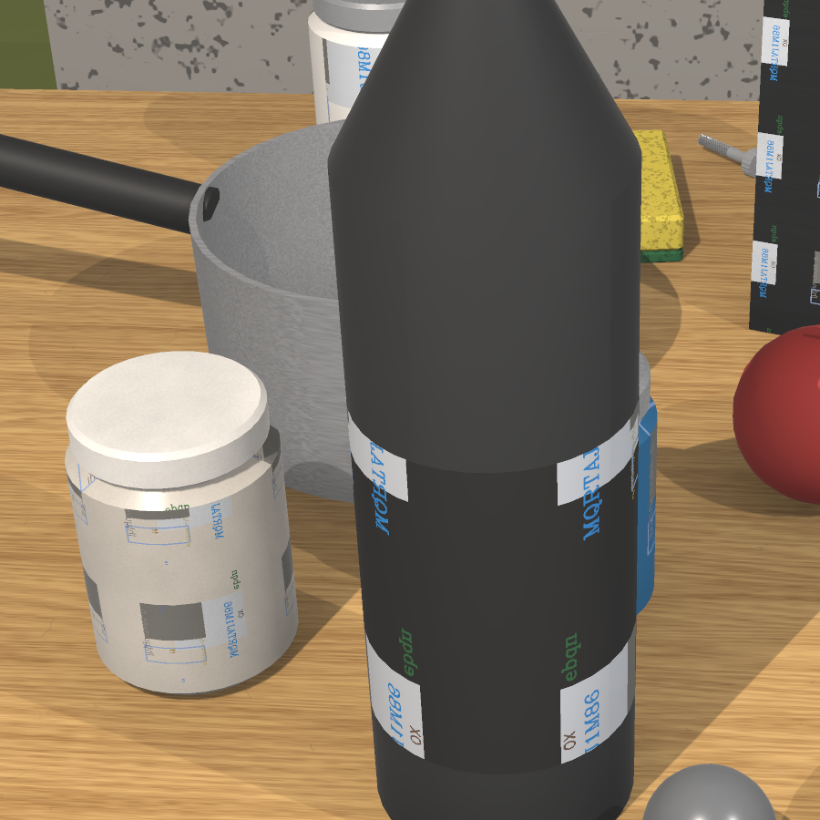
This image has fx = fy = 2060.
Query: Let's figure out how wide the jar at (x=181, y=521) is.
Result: 7cm
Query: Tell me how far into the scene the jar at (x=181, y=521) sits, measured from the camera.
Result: 69cm
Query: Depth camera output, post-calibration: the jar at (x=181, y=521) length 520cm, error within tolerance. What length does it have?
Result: I think there's been a mix-up: it looks like 12cm, not 520cm.
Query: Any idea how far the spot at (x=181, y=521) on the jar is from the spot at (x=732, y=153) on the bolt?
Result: 48cm
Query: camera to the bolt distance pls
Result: 108cm
